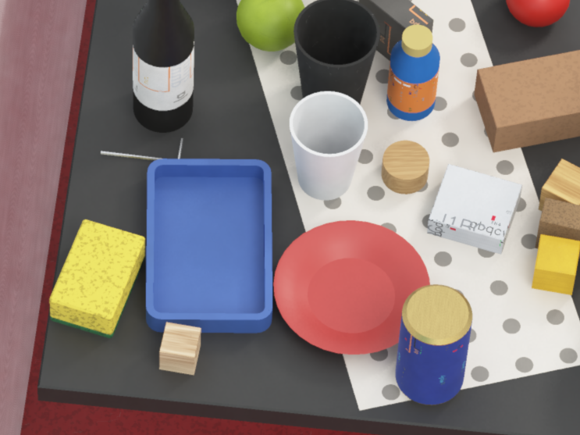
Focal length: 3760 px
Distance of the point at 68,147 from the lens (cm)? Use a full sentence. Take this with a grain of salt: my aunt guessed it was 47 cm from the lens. The camera sees the point at 68,147 at a depth of 482 cm.
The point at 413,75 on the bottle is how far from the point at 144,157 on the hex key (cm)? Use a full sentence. The 3D distance between the point at 144,157 on the hex key and the point at 413,75 on the bottle comes to 28 cm.
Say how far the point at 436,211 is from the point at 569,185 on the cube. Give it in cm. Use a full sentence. The segment joining the point at 569,185 on the cube and the point at 436,211 has a length of 13 cm.
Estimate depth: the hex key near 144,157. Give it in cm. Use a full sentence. The hex key near 144,157 sits 373 cm from the camera.
